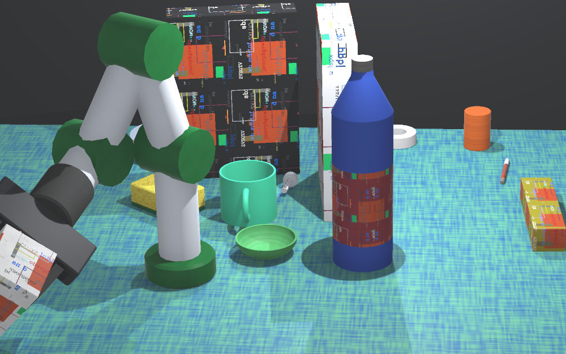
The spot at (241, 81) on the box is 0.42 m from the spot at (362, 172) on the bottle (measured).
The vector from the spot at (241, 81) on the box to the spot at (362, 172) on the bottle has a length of 0.42 m.
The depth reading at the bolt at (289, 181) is 2.6 m.
